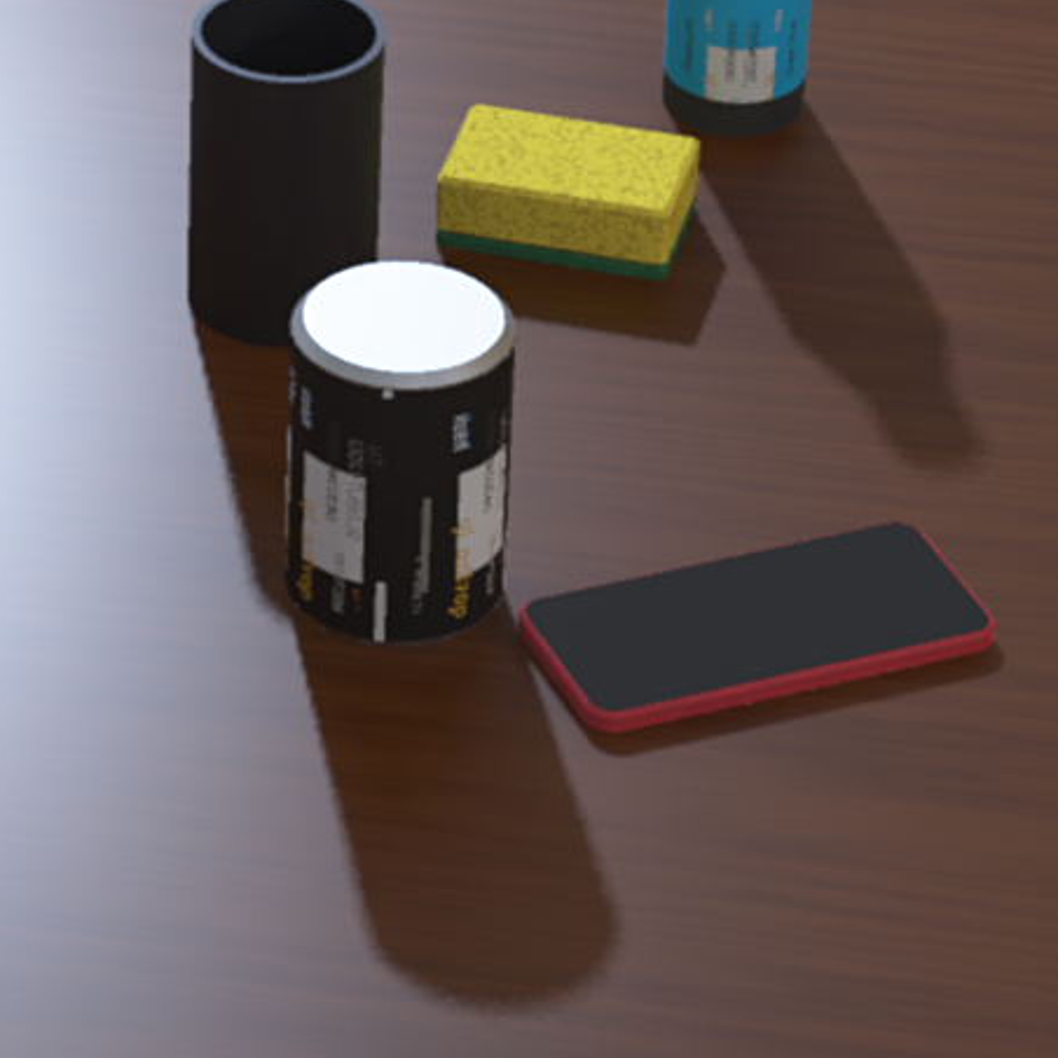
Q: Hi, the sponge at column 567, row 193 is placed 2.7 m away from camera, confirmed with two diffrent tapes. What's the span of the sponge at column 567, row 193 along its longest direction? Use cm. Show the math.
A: Distance from the camera = 270.0 cm (given)
Opposite edges: (441, 173), (691, 212)
Size in the image = √((691 - 441)² + (212 - 173)²) = 253 px
Focal length ≈ 7530 px
Physical size = distance from the camera · size in the image / focal length = 270.0 · 253 / 7530 = 9.1 cm
